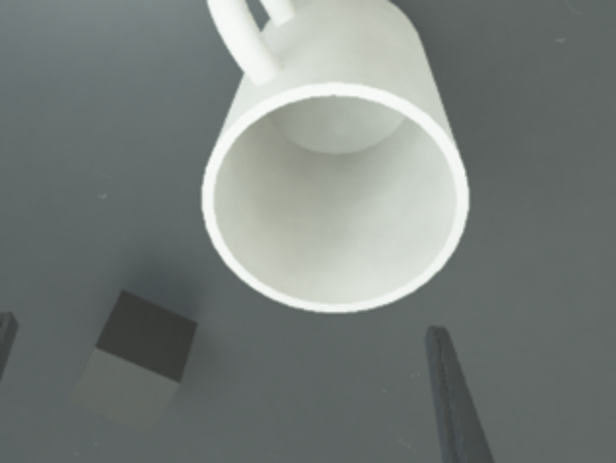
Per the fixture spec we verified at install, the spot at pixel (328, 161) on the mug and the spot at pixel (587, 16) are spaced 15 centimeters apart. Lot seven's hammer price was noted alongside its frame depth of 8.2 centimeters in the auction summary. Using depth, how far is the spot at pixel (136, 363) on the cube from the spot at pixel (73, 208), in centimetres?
roughly 10.9 centimeters

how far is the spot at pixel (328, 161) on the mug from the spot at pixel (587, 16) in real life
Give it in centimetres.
15 centimeters

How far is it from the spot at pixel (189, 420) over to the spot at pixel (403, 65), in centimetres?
roughly 37.2 centimeters

